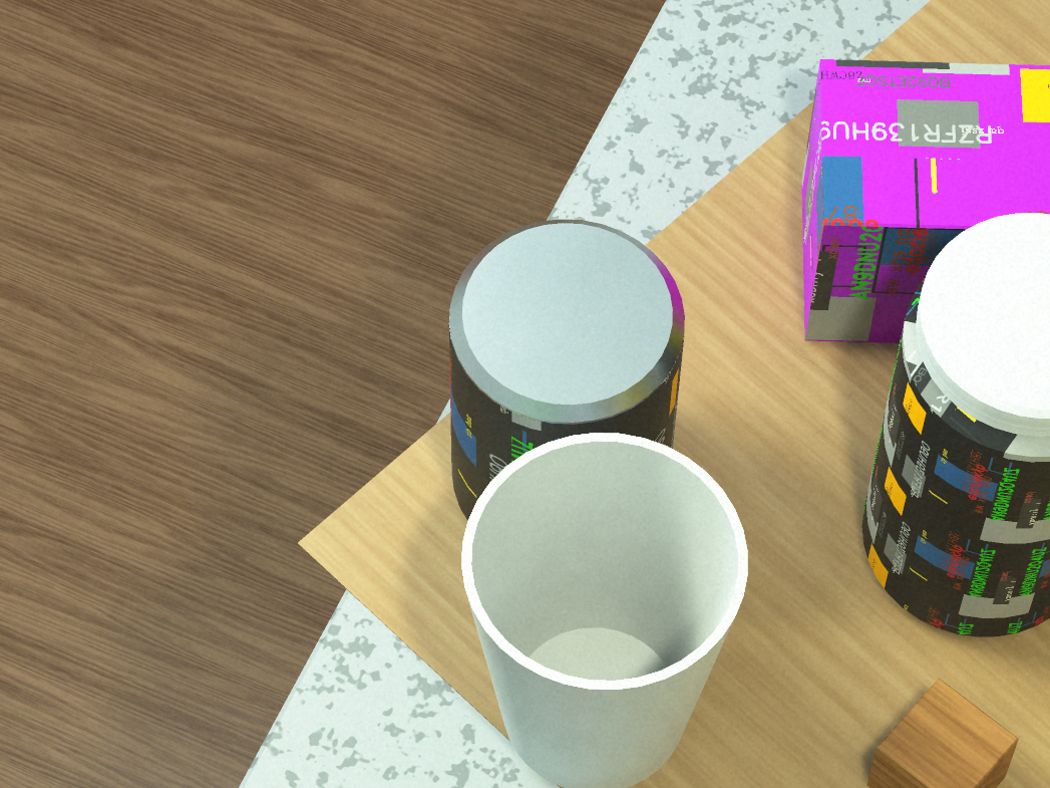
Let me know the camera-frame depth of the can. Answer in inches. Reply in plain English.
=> Its depth is about 41.3 in.
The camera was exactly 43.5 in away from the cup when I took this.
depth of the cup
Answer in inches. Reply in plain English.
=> 43.5 in.
